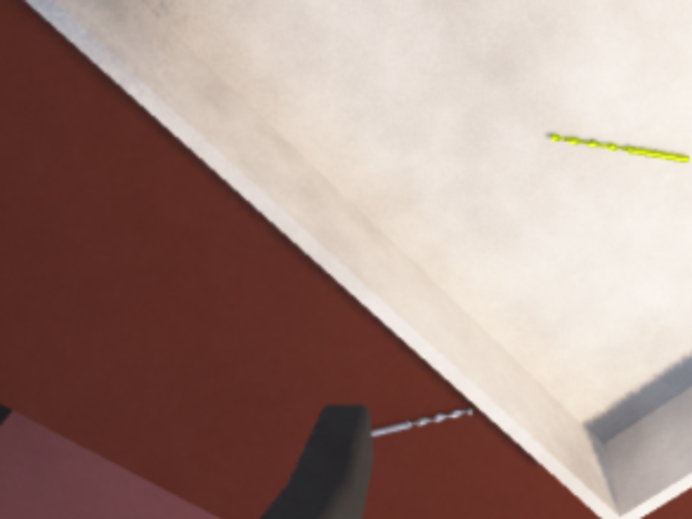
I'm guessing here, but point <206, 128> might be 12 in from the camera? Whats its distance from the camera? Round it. 10 in
